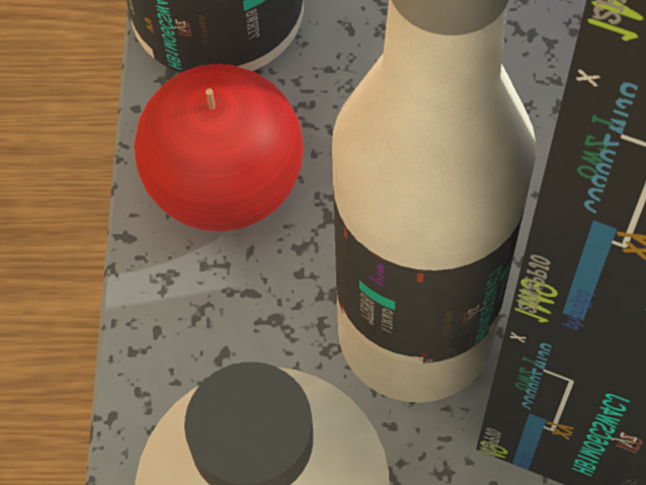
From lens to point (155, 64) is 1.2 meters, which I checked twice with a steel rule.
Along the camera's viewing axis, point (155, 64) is 1.2 meters out.
